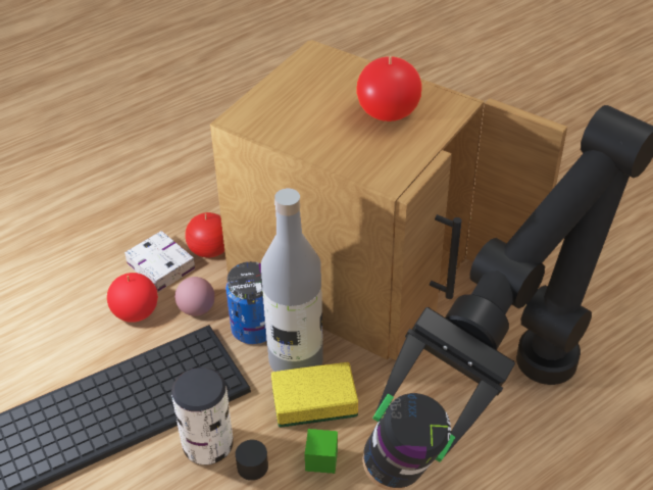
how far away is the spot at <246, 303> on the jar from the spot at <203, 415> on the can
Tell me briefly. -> About 20 cm, straight-line.
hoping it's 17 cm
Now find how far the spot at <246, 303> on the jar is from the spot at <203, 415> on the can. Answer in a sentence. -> I'd say 20 cm.
